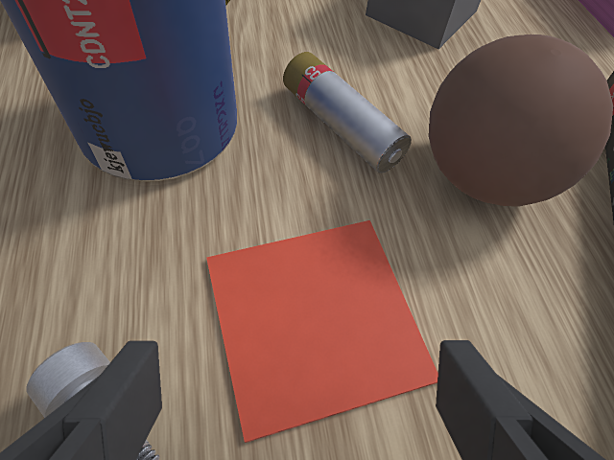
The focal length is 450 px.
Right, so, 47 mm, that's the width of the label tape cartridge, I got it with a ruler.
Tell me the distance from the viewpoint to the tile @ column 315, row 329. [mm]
165
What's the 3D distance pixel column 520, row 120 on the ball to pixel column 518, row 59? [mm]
22
